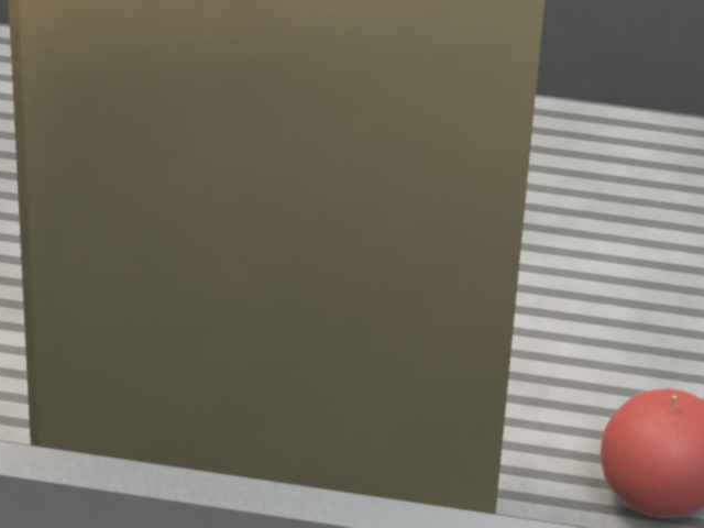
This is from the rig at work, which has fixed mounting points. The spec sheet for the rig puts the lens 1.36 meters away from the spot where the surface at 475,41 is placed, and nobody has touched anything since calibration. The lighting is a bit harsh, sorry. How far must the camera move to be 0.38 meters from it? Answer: That comes to 0.98 meters.
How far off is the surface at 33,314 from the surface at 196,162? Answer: It comes to 0.12 meters.
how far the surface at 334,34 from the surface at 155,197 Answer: Straight line: 0.12 meters.
